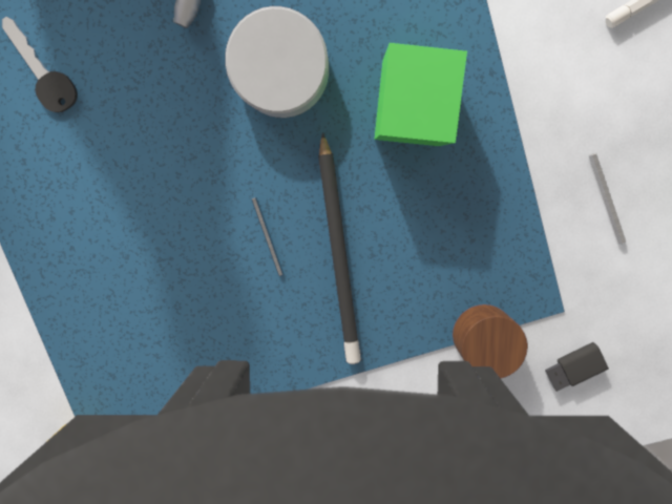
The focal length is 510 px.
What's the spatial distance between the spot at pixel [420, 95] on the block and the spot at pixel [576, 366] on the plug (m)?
0.176
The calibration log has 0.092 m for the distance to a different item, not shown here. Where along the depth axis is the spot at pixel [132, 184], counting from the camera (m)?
0.279
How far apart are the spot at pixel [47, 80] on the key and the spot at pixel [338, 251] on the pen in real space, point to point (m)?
0.175
